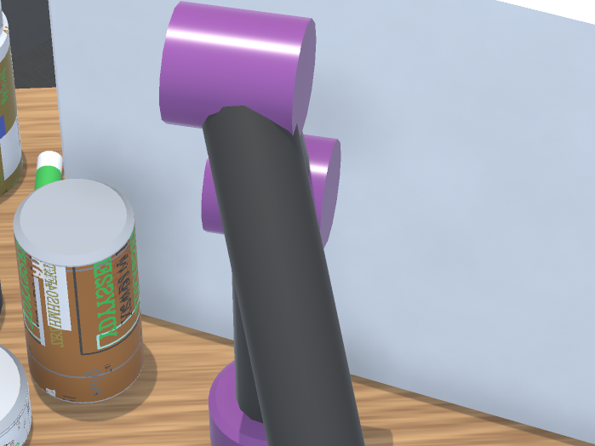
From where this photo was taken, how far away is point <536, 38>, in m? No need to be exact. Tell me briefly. Approximately 1.3 metres.
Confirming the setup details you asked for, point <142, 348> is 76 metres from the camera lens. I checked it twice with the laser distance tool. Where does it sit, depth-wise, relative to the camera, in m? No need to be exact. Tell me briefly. That 76 metres doesn't fit this picture. I'd estimate 1.6 metres.
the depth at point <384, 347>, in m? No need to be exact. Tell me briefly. Roughly 1.5 metres.
